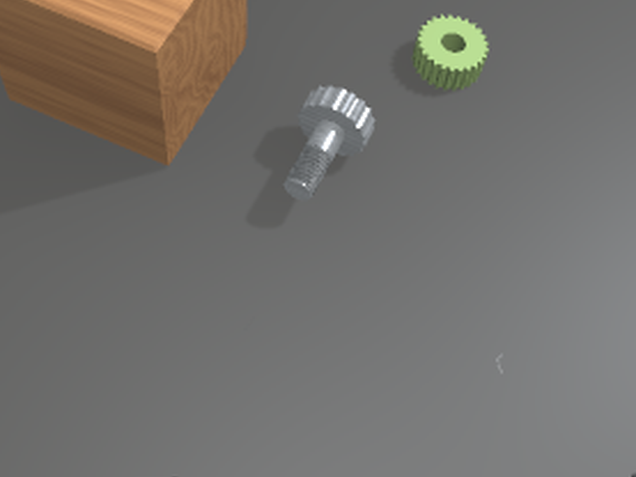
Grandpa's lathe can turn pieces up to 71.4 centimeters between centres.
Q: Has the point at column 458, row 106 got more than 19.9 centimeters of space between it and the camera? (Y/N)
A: Y
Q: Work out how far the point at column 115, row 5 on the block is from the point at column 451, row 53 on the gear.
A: 9.6 centimeters
